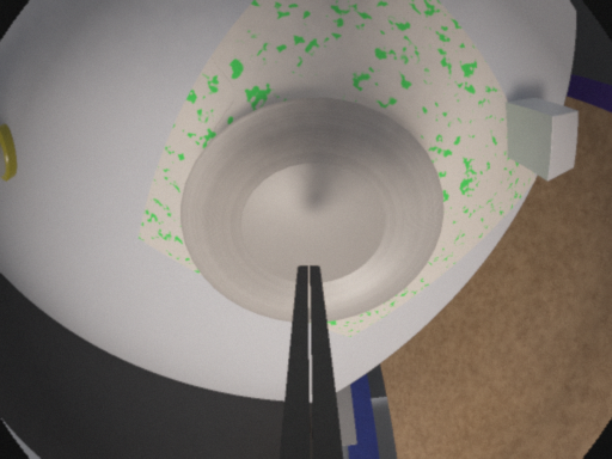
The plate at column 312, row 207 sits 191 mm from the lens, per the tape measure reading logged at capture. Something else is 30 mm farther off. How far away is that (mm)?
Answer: 221 mm.
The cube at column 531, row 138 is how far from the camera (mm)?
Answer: About 115 mm.
